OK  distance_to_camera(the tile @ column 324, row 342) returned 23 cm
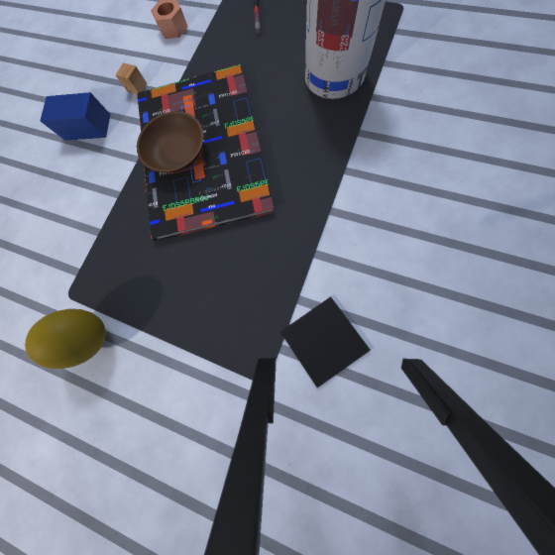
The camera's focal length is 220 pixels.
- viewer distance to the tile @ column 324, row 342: 23 cm
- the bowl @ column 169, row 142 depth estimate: 28.3 cm
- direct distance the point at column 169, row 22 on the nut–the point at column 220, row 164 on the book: 25.4 cm
